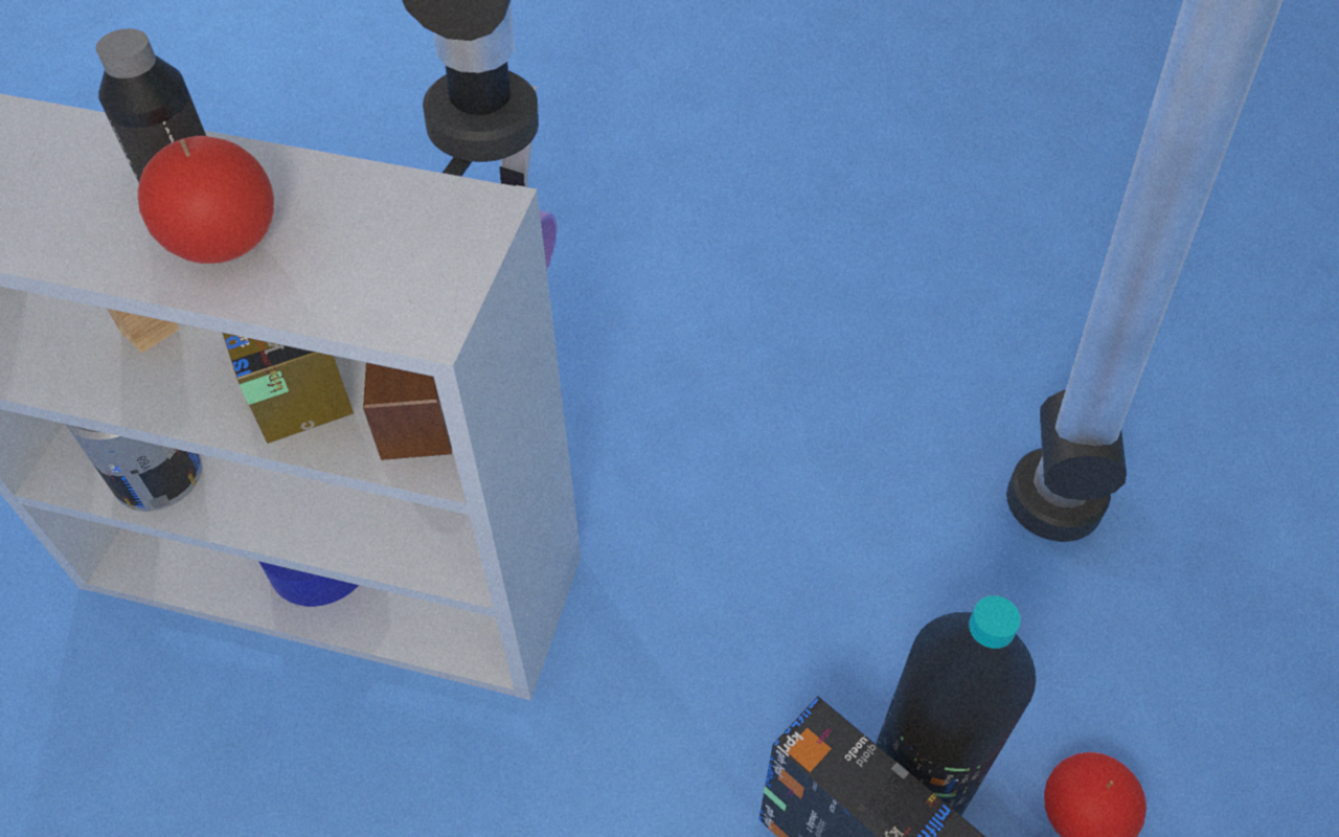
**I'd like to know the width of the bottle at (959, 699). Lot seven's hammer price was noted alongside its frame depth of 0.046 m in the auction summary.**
0.083 m

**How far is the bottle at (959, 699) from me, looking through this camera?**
0.799 m

